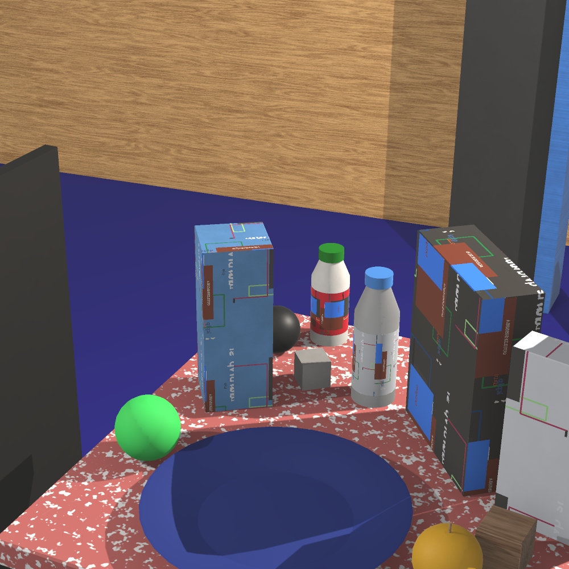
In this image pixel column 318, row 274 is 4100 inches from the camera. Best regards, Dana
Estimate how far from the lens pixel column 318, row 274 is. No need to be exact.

About 53 inches, going by the photo. Is 4100 inches a typo?

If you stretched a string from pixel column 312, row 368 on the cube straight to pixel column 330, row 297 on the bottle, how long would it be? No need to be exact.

~4 inches

